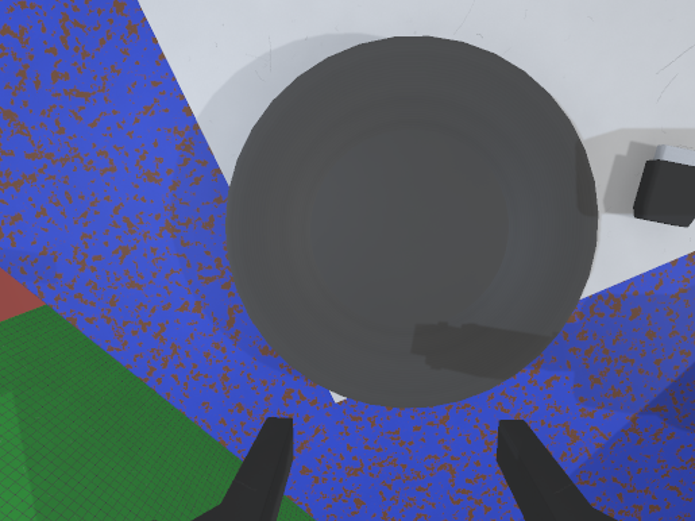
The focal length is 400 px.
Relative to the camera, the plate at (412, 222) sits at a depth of 22 cm.
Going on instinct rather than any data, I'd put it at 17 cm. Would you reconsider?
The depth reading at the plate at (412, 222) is 22 cm.
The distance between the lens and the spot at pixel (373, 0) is 20 cm.
